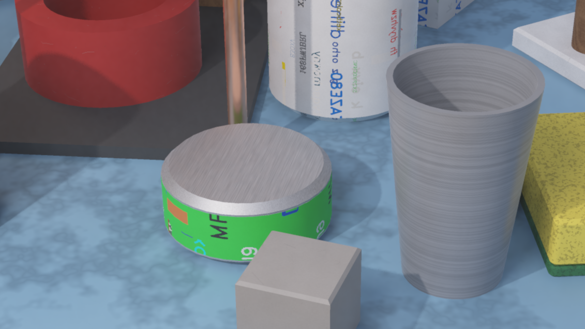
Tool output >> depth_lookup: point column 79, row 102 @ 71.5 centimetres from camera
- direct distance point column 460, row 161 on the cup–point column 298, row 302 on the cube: 9.1 centimetres.
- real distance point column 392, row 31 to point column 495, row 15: 17.4 centimetres.
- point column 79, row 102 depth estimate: 71.5 centimetres.
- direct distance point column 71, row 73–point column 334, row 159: 16.1 centimetres.
